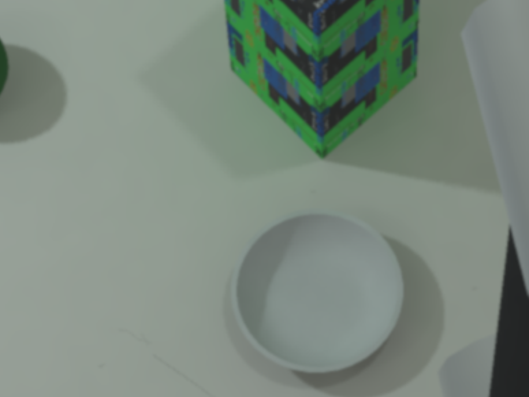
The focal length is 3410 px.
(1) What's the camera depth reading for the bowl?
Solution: 5.9 feet
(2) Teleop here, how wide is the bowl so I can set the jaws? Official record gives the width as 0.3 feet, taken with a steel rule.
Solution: 0.3 feet
